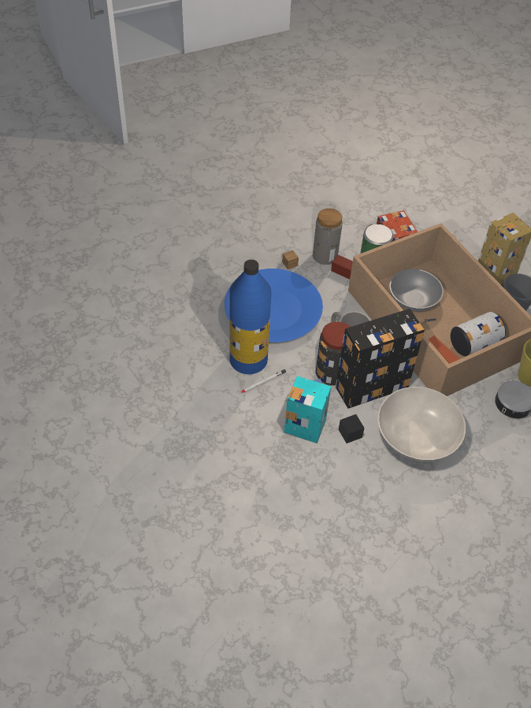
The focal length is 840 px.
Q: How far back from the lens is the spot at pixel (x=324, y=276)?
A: 212 cm.
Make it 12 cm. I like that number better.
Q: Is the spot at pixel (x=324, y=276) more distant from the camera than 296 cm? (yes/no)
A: No.
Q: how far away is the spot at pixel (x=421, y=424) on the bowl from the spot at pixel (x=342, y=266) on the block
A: 48 cm.
